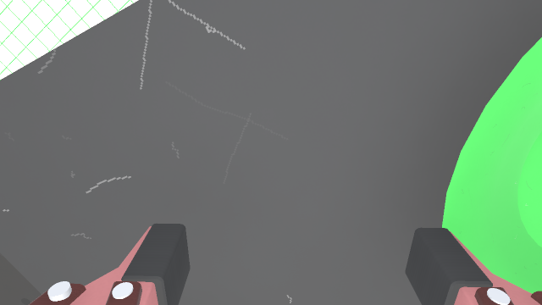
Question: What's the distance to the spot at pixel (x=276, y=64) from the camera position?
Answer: Somewhere near 107 mm.

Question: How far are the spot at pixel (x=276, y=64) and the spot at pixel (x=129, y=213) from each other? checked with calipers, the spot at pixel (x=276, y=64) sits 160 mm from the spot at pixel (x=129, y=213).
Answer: I get 160 mm.

